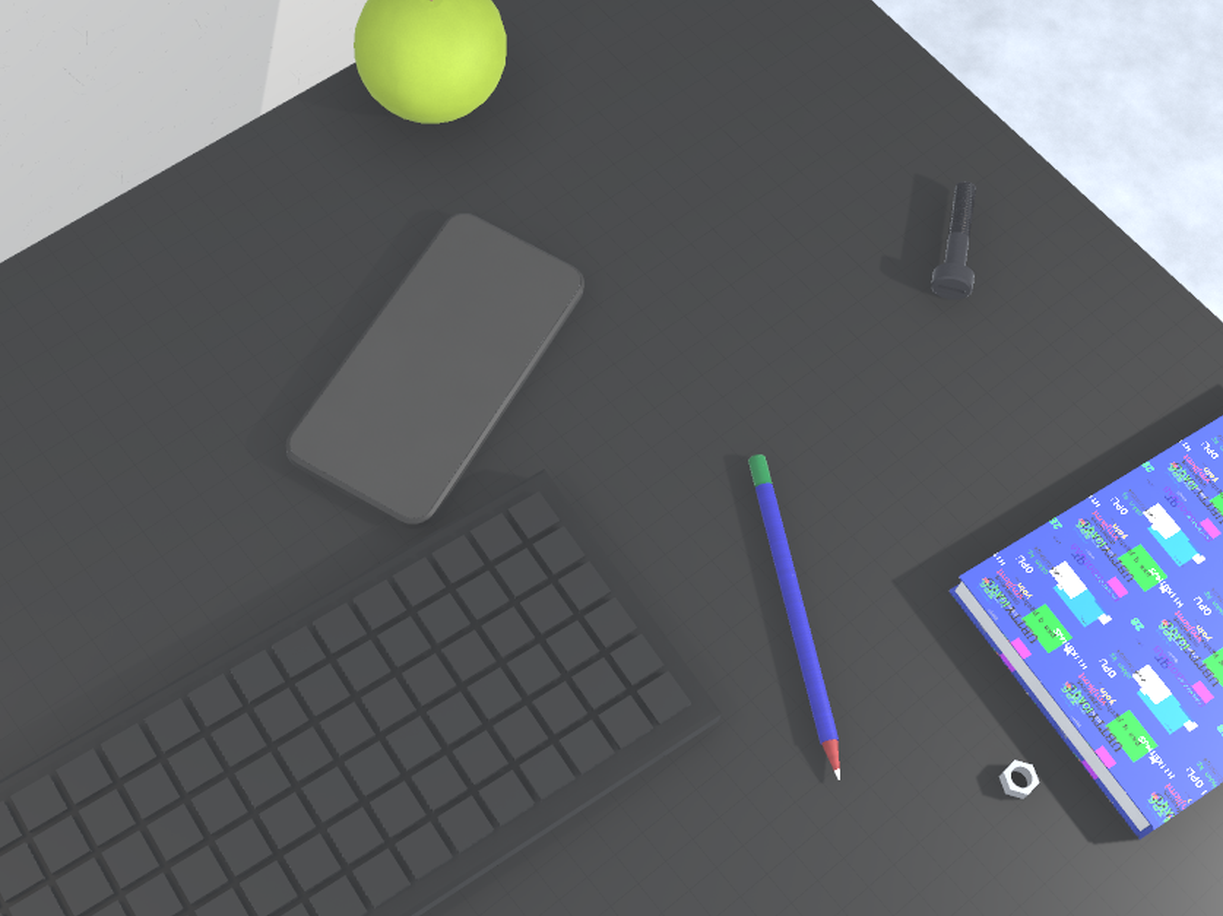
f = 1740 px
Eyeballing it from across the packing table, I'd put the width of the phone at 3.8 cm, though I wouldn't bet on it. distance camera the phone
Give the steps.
True span ≈ 7.3 cm
Edges: (371, 324), (503, 412)
Span in pixels = √((503 − 371)² + (412 − 324)²) = 159 px
Depth = focal length × true span / span in pixels = 1740 × 7.3 / 159 = 79.9 cm
